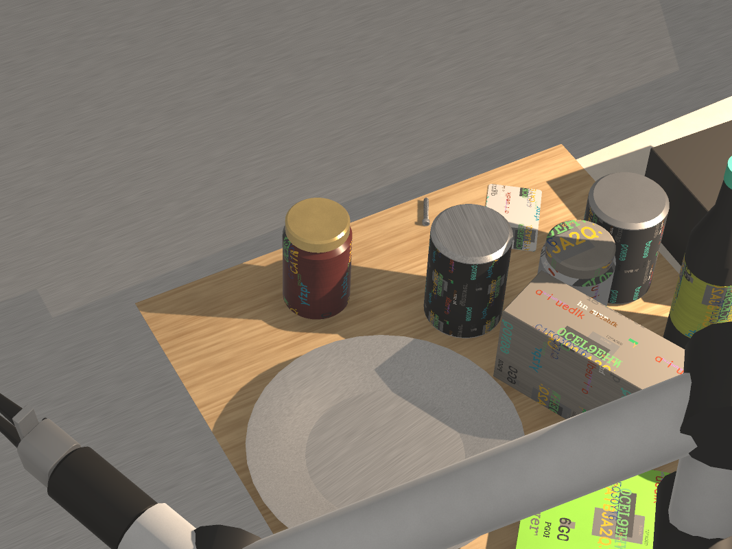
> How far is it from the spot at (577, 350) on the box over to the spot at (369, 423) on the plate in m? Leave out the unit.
0.2
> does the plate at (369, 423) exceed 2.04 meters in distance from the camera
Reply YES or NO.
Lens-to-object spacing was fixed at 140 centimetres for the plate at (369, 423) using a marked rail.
NO
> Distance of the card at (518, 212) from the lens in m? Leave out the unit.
1.58
